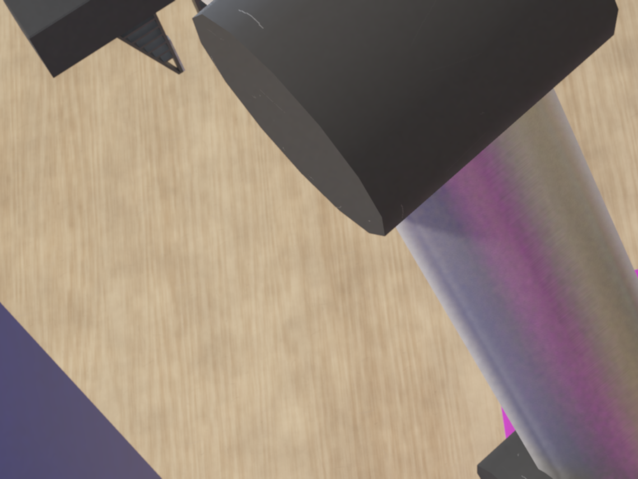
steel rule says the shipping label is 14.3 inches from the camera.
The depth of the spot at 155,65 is 88.7 inches.
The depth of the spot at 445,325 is 79.3 inches.
